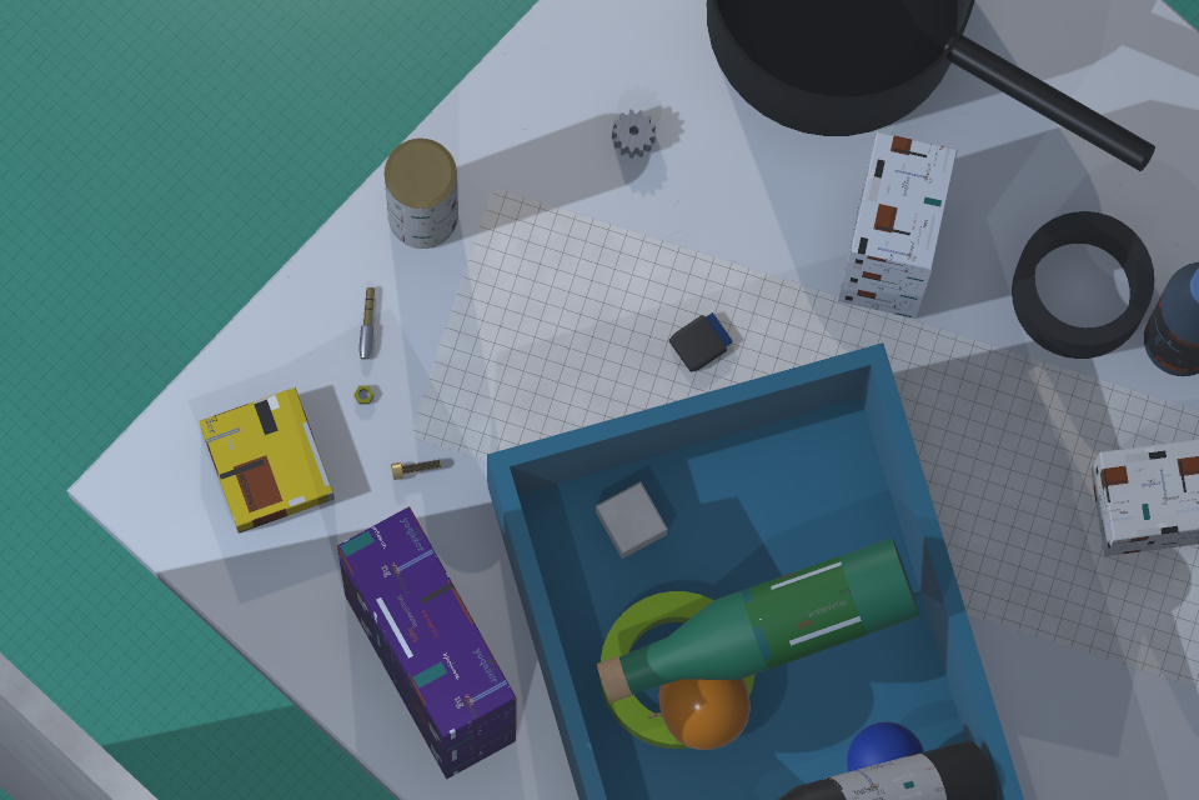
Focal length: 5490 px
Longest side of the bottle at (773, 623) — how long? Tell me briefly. Probably 0.23 meters.
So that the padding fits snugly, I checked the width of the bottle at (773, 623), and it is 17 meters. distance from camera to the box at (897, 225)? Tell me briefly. Roughly 3.97 meters.
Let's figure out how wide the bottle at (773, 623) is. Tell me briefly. That 17 meters doesn't fit this picture. I'd estimate 0.06 meters.
